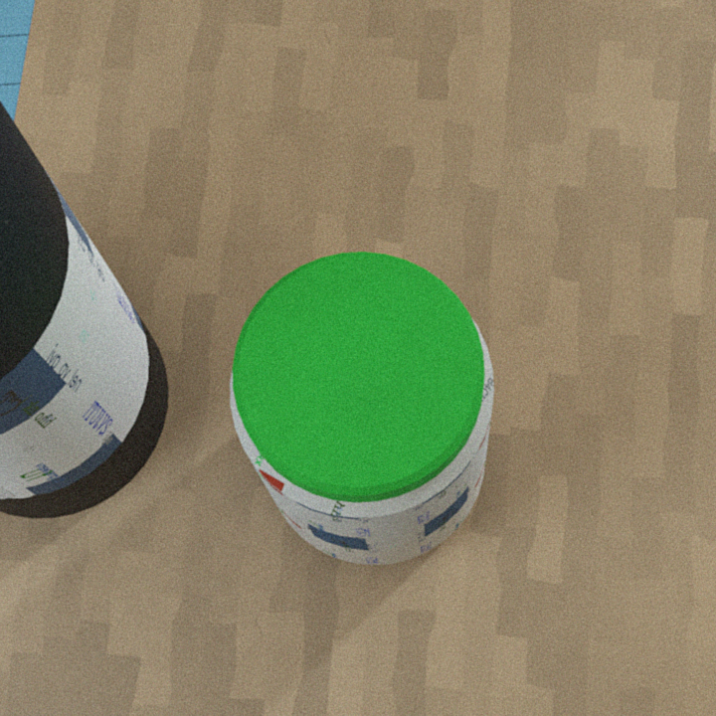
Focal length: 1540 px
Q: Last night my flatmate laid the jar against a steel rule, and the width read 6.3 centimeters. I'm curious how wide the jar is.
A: 6.3 centimeters
